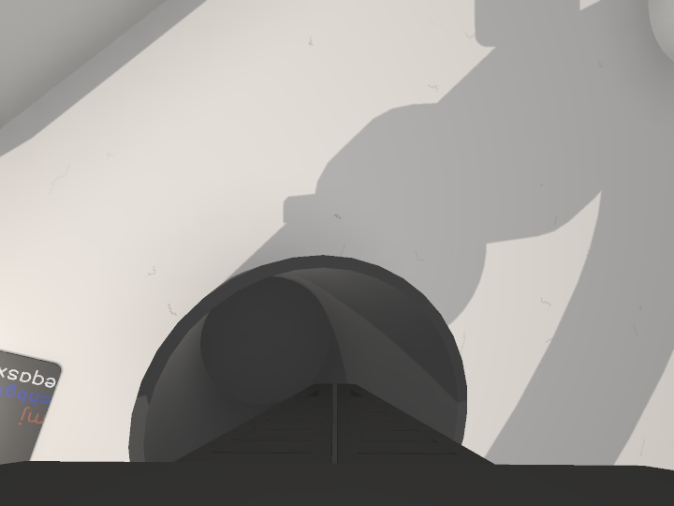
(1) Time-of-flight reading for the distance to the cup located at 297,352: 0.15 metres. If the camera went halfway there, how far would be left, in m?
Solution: That would be 0.075 metres.
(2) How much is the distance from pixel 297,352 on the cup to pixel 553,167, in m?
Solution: The Euclidean distance from pixel 297,352 on the cup to pixel 553,167 measures 0.122 metres.
